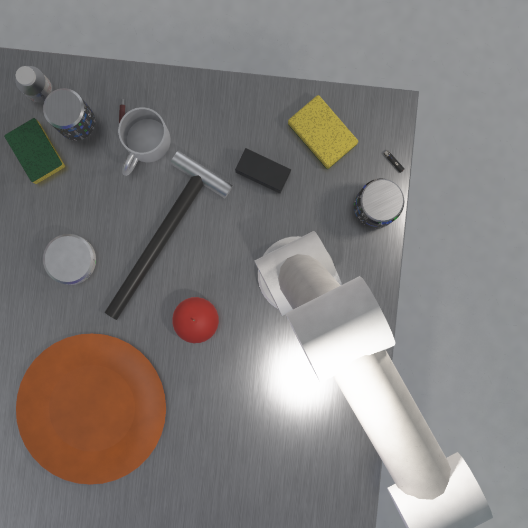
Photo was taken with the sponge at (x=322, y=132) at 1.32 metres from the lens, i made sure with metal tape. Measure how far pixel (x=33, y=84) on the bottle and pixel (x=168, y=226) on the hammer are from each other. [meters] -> Approximately 0.24 metres.
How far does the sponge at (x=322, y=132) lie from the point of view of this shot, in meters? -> 1.32 metres.
